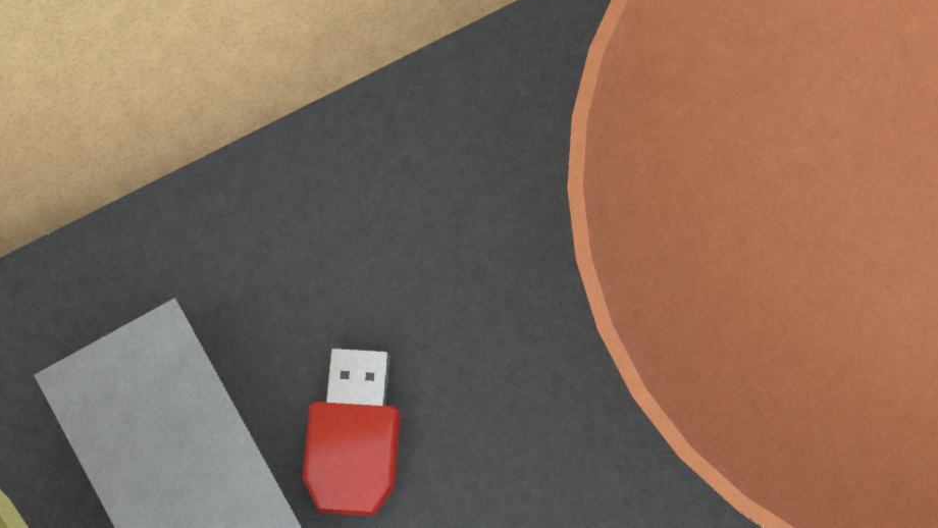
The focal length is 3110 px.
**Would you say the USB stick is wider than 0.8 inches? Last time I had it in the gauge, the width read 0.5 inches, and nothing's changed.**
No

